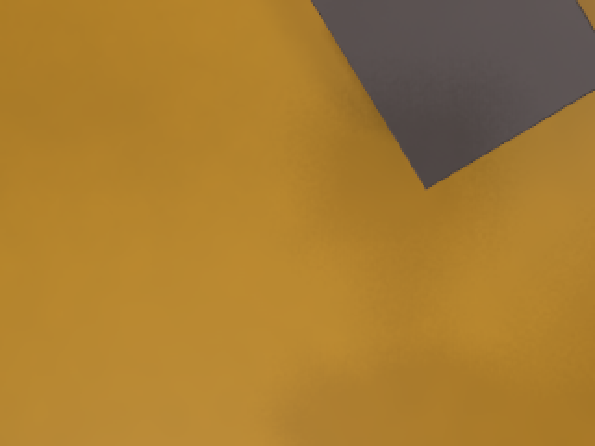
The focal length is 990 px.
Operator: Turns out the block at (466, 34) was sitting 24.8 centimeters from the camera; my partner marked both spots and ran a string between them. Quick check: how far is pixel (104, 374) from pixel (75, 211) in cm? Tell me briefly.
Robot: It comes to 5.8 centimeters.
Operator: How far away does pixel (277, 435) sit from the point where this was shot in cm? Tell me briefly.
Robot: 34.5 centimeters.
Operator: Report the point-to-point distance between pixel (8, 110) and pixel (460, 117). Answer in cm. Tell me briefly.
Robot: Straight line: 16.9 centimeters.
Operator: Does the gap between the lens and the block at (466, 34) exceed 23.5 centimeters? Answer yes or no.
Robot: Yes
